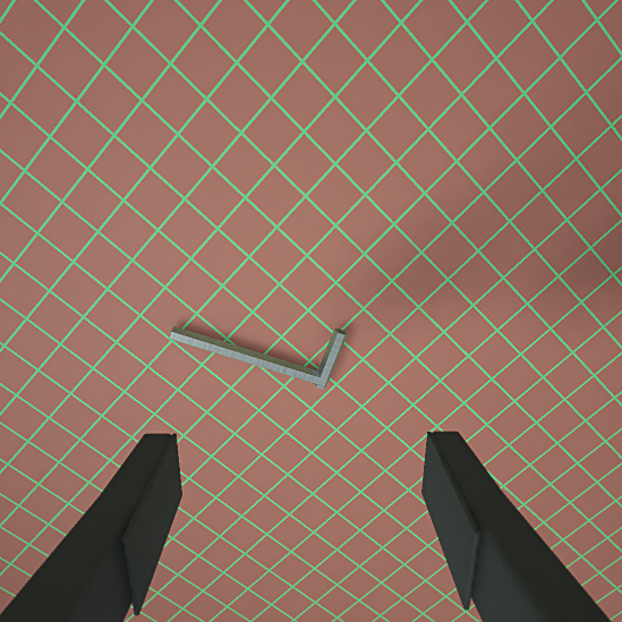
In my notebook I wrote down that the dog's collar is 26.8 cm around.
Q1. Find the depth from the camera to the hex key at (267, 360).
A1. I'd say 17.8 cm.

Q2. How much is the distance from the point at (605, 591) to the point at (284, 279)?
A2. Estimated: 23 cm.

